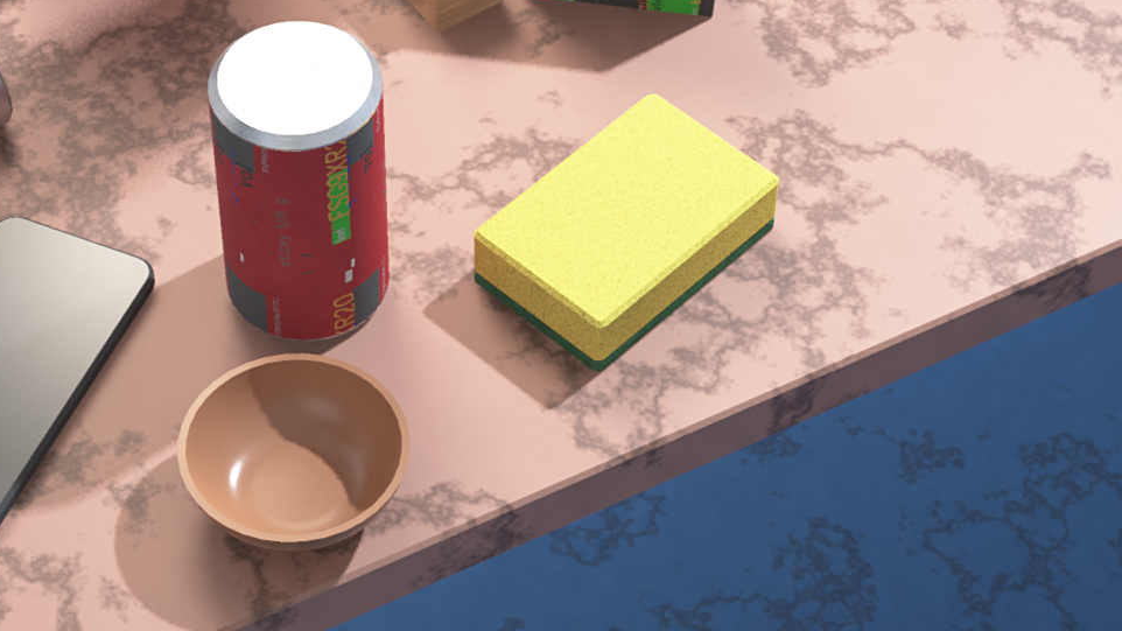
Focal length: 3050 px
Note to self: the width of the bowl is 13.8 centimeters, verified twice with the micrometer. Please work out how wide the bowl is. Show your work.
True size ≈ 13.8 cm (your figure)
There's nothing to calculate: the width is 13.8 cm.
